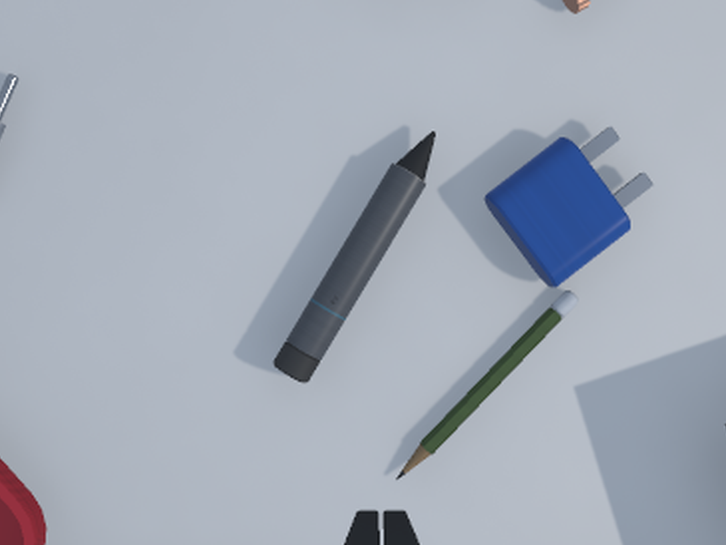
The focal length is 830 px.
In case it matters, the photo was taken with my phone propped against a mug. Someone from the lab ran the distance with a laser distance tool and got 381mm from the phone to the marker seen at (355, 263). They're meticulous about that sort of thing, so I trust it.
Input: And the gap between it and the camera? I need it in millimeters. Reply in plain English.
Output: It's 381mm, as stated.
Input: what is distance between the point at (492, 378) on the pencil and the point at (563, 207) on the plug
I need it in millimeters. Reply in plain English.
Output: 87mm
